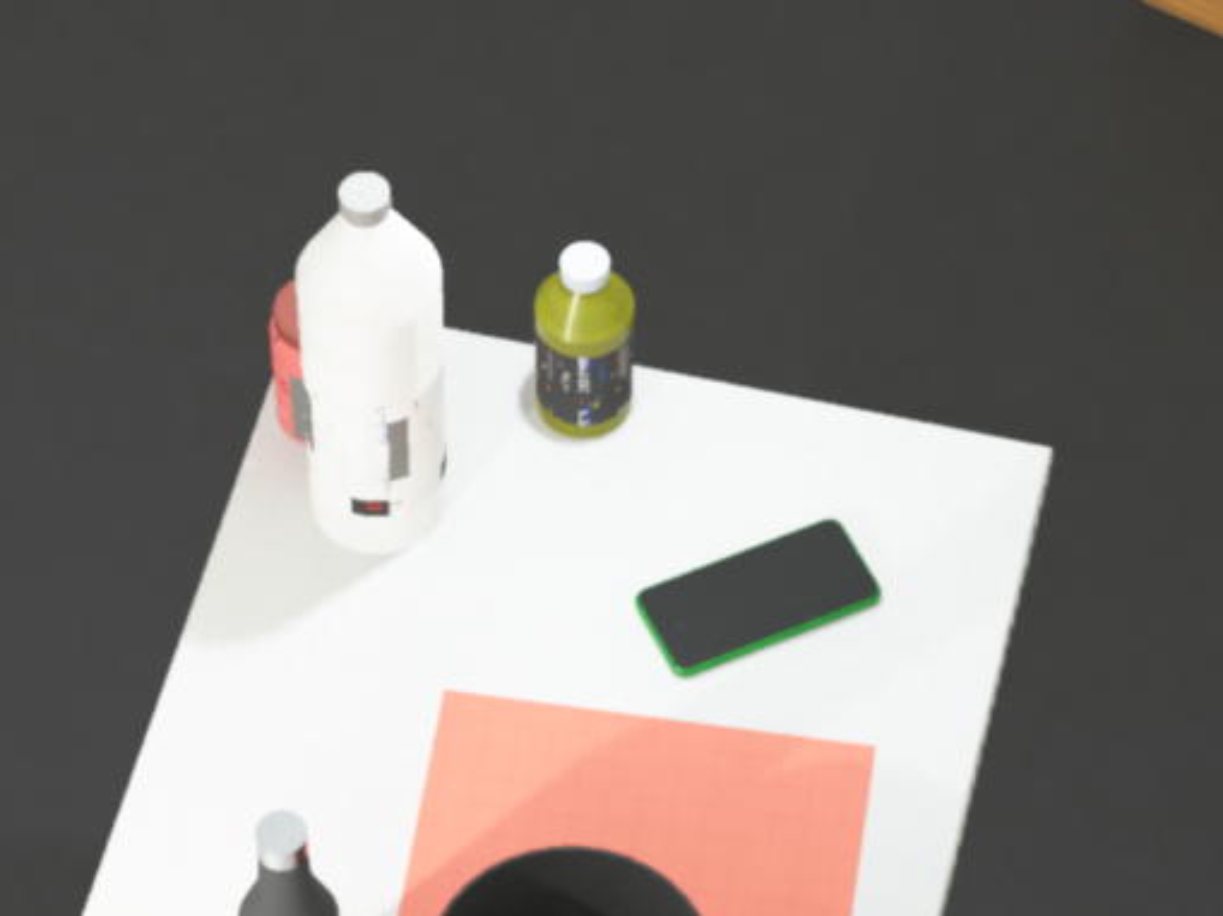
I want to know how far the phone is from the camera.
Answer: The camera is 3.2 m from the phone.
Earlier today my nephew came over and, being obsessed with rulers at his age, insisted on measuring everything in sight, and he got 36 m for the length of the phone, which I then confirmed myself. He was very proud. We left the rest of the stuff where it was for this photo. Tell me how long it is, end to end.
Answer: About 0.14 m, going by the photo. Is 36 m a typo?
